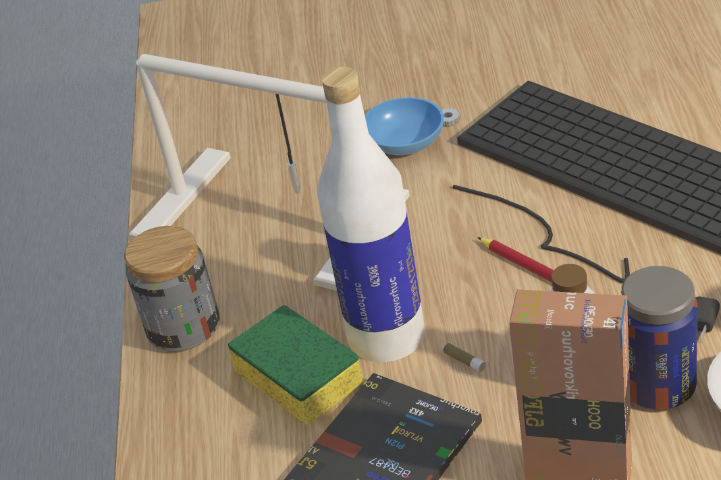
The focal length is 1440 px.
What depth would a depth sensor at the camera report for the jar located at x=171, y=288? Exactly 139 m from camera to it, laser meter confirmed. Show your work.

139 m can't be right, so I'll go by the picture.
True size ~ 12.1 cm
Endpoints: (152, 229), (192, 347)
Size in the image = sqrt((192 - 152)**2 + (347 - 229)**2) = 125 px
Depth = focal length * true size / size in the image = 1440 * 12.1 / 125 = 139.4 cm
